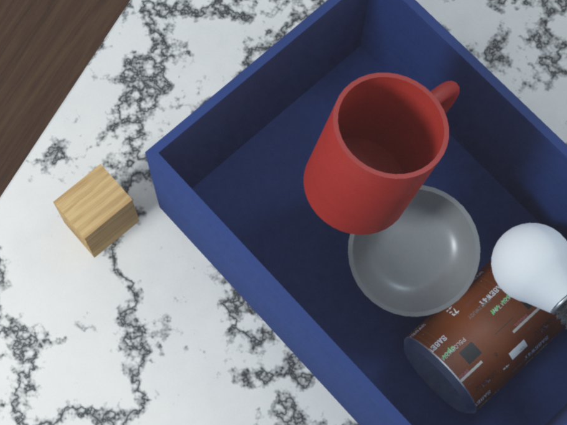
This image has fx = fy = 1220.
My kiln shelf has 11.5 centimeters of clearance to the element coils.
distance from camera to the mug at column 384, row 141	80.9 centimeters
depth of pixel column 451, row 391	80 centimeters
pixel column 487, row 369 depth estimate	79 centimeters
